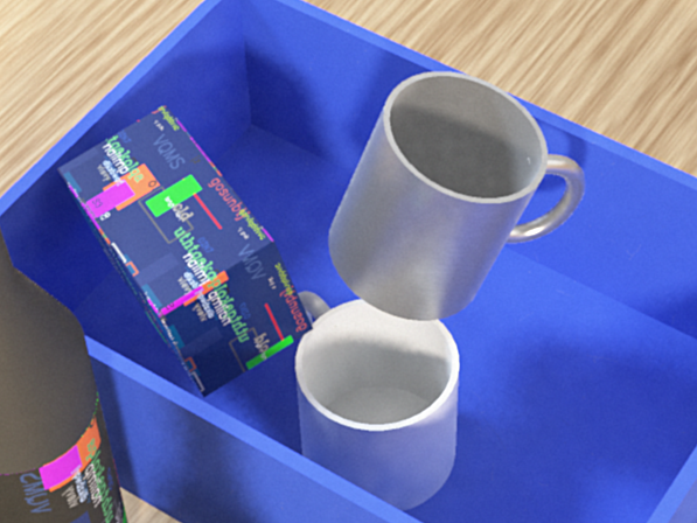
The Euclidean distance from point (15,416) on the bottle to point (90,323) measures 10.5in.
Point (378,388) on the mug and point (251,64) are 8.7in apart.
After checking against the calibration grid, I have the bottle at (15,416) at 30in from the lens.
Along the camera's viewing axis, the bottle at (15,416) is 30in out.
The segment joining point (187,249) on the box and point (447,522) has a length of 7.9in.
